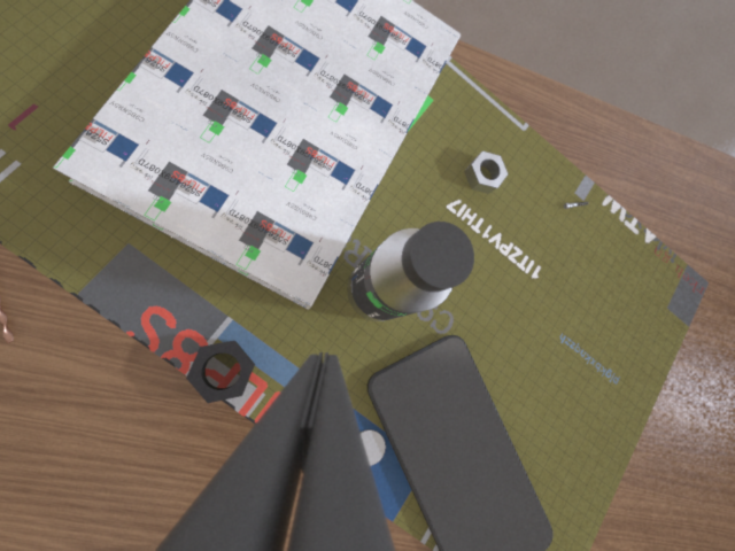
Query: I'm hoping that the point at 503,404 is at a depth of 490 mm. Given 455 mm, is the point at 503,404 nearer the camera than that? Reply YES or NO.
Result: YES
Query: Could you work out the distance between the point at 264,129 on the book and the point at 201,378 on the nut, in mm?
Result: approximately 155 mm
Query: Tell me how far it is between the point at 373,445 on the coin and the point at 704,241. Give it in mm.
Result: approximately 341 mm
